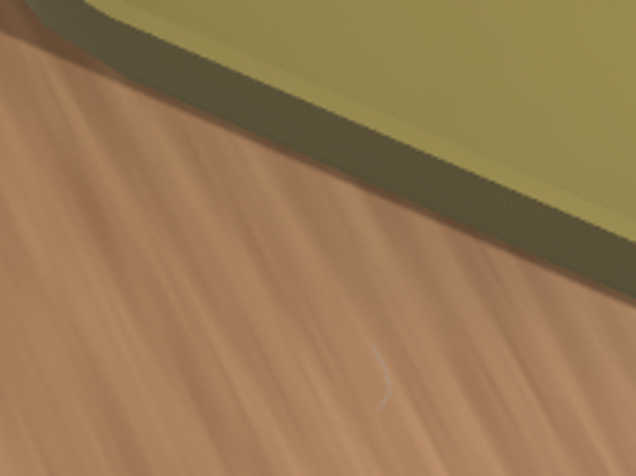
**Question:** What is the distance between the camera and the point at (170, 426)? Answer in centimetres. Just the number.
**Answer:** 21.3

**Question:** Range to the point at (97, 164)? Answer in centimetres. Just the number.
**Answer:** 22.4

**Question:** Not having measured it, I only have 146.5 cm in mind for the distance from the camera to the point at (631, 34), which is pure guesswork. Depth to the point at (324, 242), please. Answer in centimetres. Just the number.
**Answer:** 22.2

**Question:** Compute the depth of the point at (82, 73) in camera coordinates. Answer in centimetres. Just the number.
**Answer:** 22.9

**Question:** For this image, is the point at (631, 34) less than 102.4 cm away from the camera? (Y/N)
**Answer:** Y

